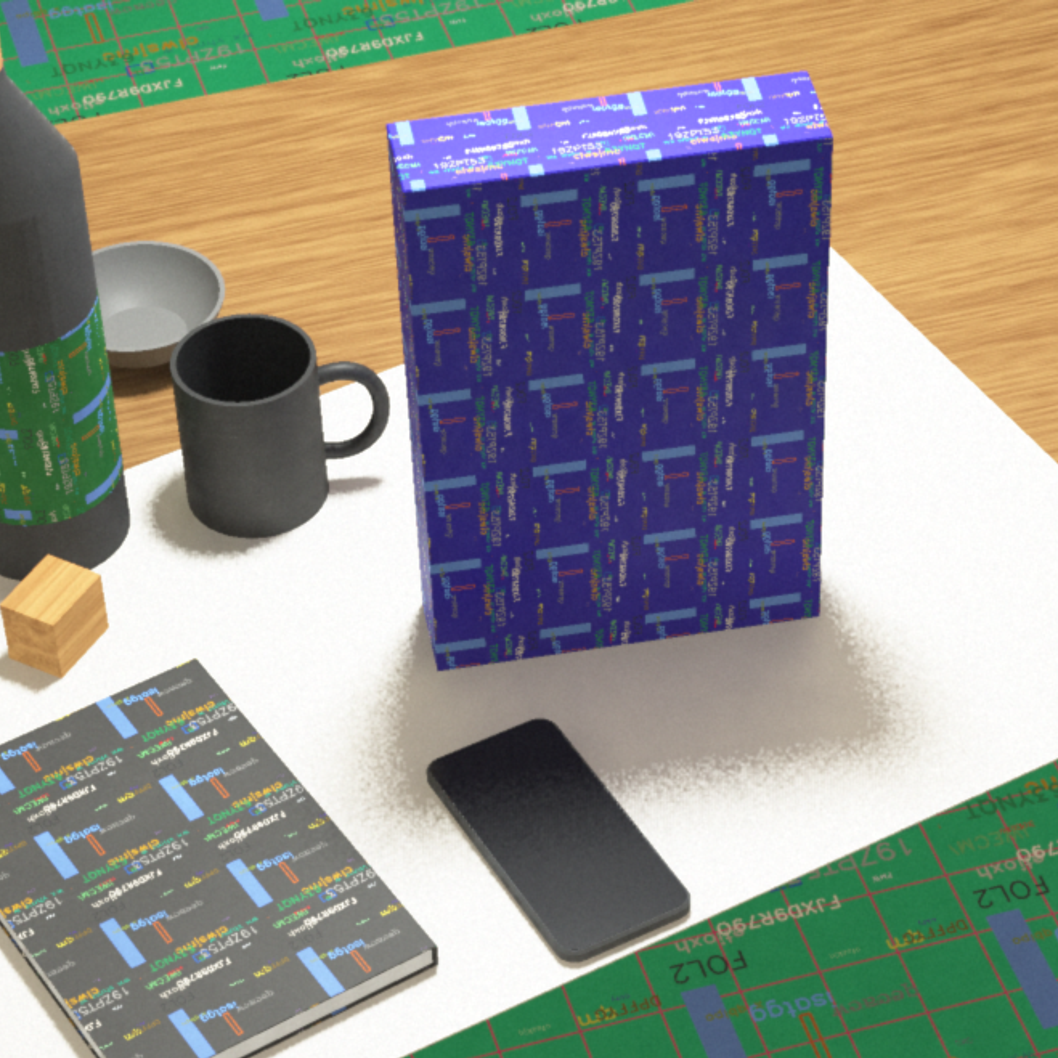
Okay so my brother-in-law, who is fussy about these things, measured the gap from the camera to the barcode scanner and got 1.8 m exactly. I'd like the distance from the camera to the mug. 1.91 m
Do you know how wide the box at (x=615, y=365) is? 0.2 m
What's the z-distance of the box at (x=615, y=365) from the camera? 1.77 m
